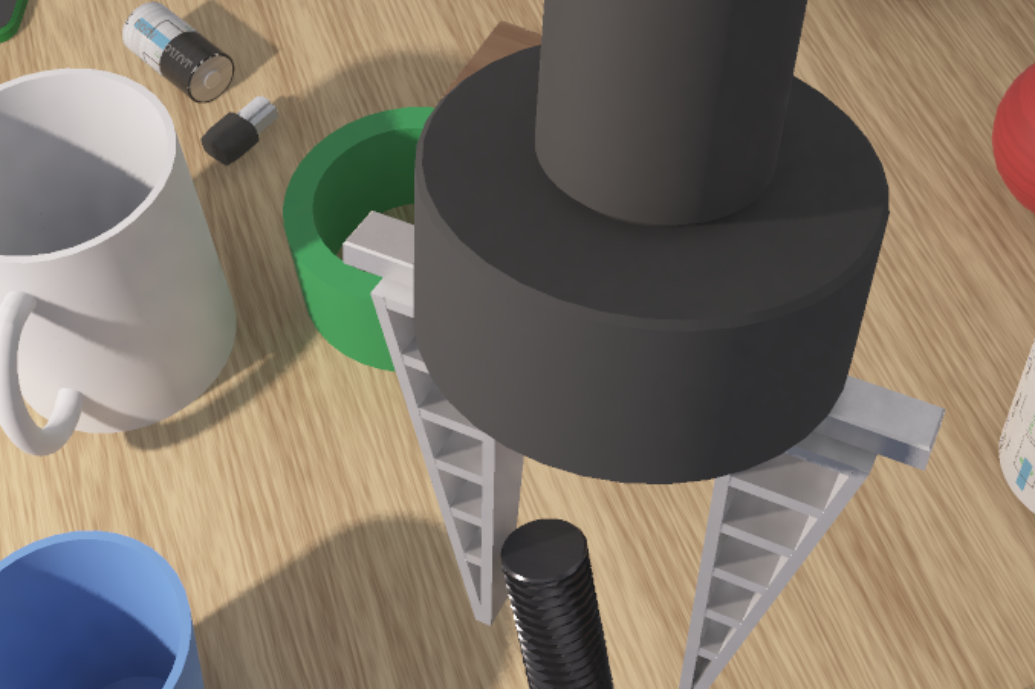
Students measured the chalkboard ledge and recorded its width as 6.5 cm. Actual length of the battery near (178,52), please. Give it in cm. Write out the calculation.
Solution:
Distance ≈ 72.3 cm
Endpoints: (130, 13), (224, 89)
Span in pixels = √((224 − 130)² + (89 − 13)²) = 121 px
Focal length ≈ 1590 px
True span = distance × span in pixels ÷ focal length = 72.3 × 121 ÷ 1590 = 5.5 cm
